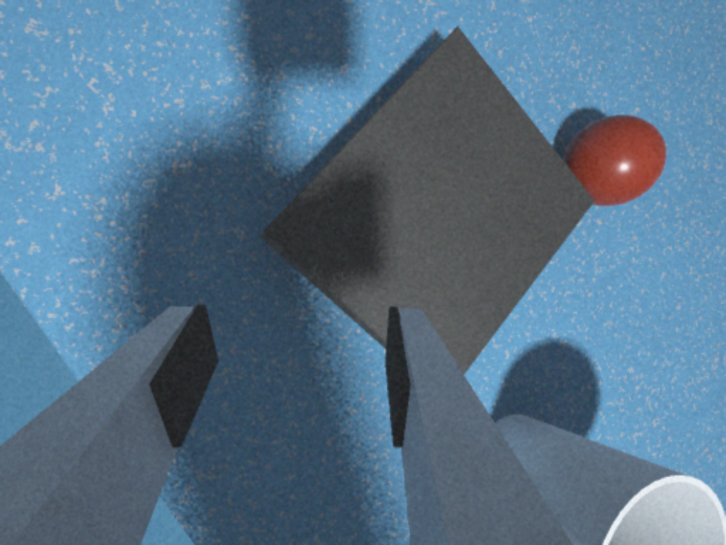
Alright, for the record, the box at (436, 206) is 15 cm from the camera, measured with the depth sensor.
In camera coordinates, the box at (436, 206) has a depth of 15 cm.
